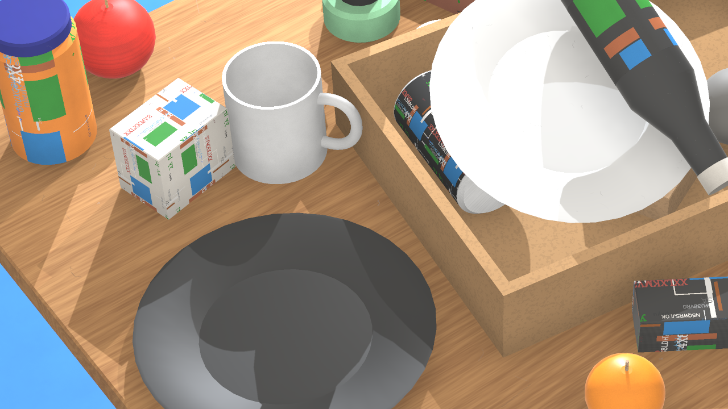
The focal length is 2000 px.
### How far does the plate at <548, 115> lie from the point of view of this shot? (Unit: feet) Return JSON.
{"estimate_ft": 5.4}

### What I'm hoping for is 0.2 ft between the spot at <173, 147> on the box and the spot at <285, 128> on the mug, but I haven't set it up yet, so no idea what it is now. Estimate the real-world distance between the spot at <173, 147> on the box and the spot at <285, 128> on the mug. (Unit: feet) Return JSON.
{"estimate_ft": 0.3}

